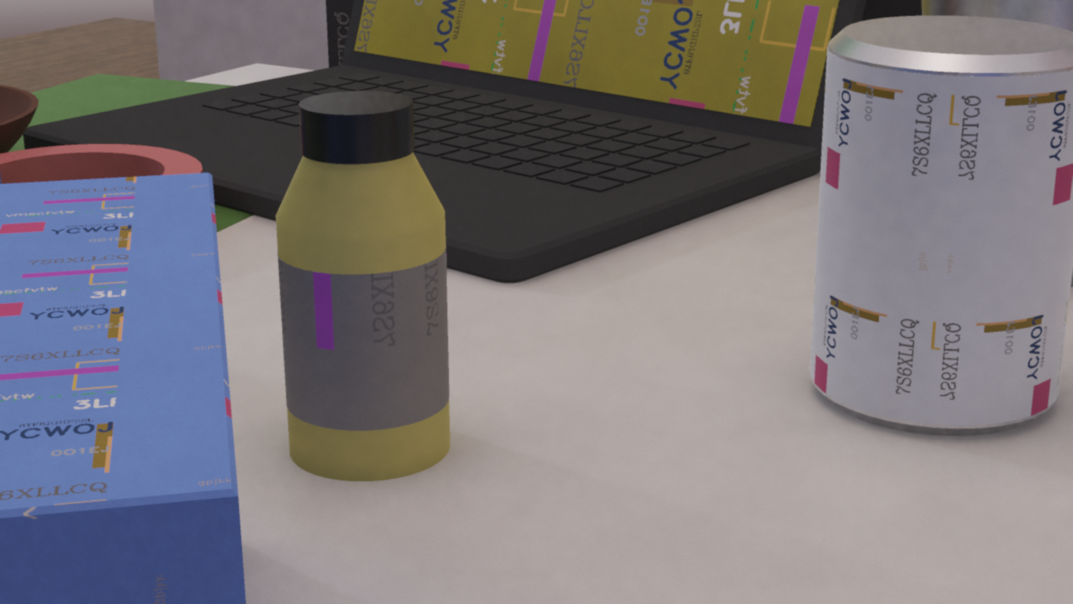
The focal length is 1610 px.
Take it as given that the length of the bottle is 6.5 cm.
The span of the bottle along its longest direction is 6.5 cm.
